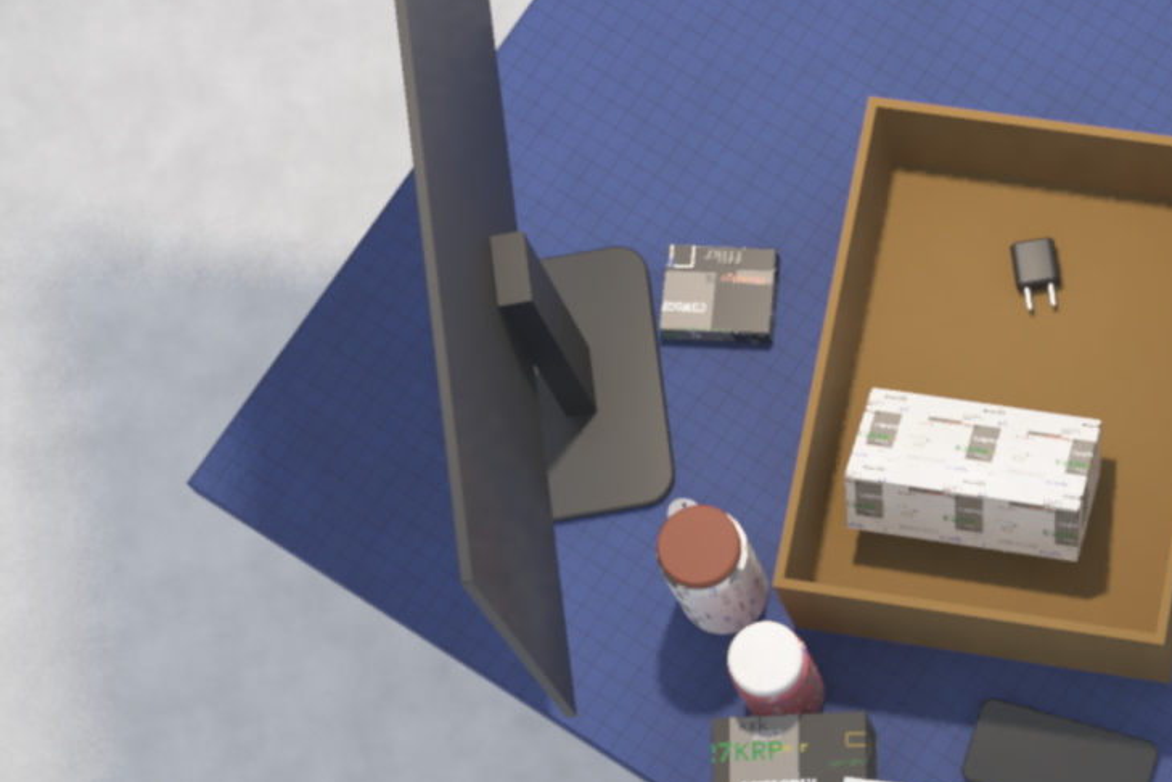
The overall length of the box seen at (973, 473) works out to 0.19 meters.
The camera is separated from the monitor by 3.17 meters.
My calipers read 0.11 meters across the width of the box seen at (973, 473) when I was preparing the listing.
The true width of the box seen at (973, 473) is 0.11 meters.
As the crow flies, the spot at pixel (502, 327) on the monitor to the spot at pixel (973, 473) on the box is 0.38 meters.
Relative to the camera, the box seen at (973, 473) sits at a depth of 3.24 meters.
